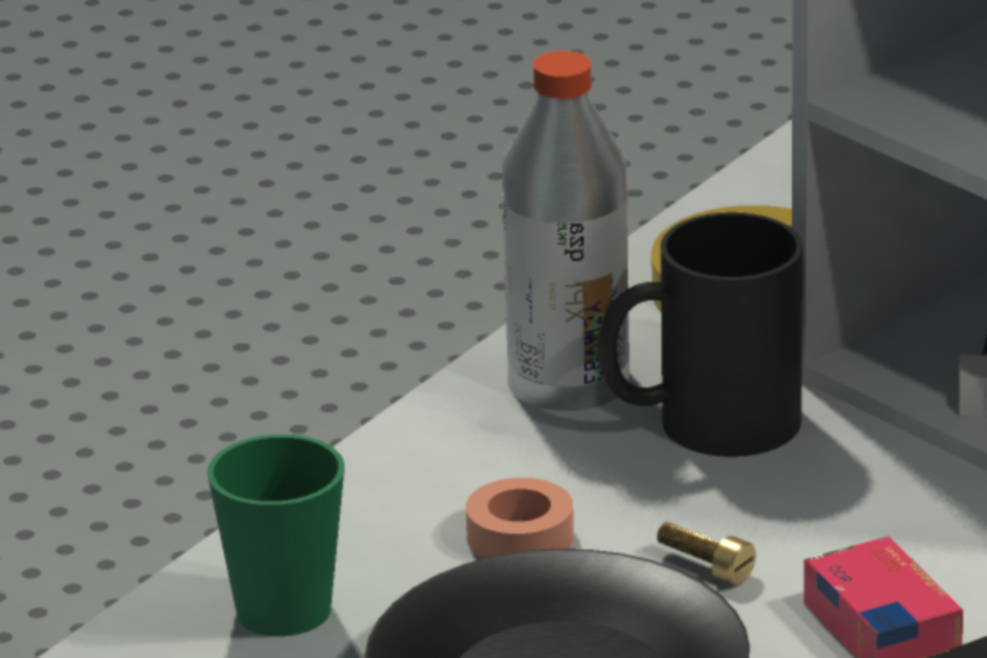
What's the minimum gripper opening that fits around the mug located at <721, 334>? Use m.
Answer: around 0.1 meters
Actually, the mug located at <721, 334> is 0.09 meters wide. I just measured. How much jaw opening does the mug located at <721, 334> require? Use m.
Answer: 0.09 meters
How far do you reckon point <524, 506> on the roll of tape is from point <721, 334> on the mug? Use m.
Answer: around 0.12 meters
